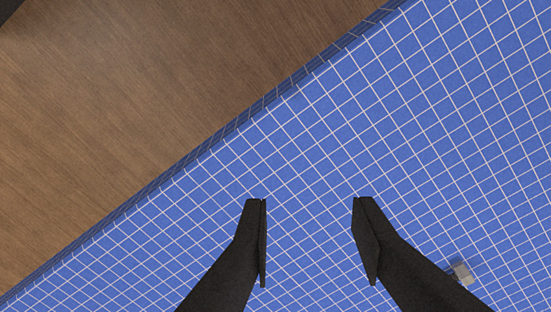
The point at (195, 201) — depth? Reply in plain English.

Estimated at 19.8 centimeters.

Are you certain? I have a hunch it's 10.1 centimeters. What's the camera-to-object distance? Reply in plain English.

I'd say 19.8 centimeters.

